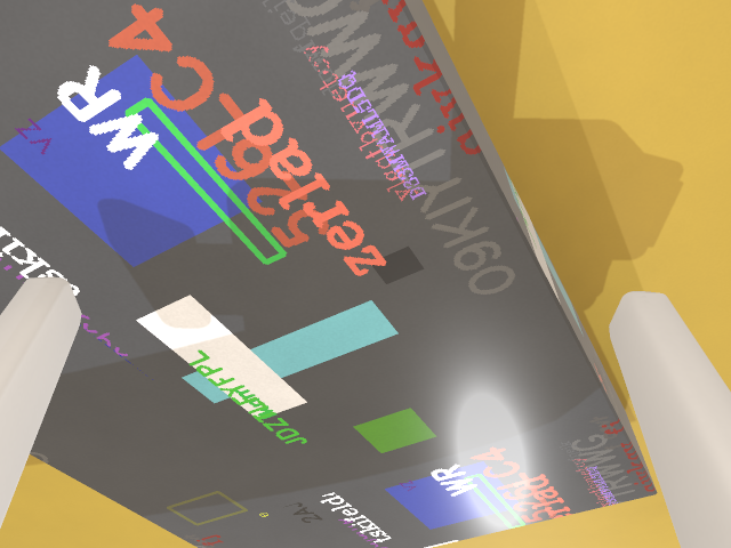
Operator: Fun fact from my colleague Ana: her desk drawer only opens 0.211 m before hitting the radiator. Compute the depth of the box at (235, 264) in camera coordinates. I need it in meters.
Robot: 0.14 m
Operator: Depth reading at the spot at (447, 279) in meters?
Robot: 0.145 m
